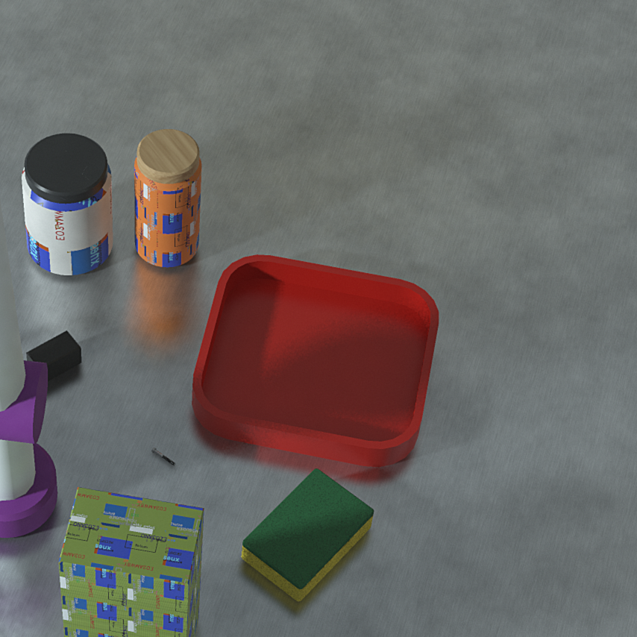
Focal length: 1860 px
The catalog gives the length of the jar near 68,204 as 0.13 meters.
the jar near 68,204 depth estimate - 1.61 meters
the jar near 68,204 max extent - 0.13 meters
